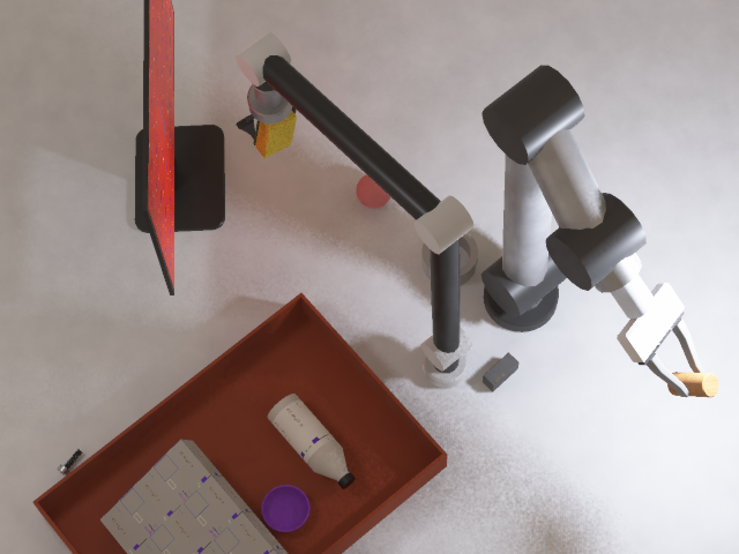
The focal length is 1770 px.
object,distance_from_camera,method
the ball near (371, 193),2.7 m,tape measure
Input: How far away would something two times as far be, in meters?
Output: That would be 5.4 m.
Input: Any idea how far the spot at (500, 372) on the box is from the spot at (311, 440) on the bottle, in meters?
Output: It comes to 0.3 m.
